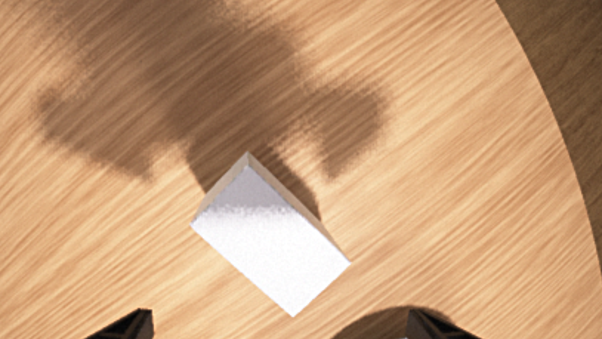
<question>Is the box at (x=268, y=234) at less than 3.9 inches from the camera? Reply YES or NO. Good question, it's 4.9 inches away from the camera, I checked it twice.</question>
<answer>NO.</answer>
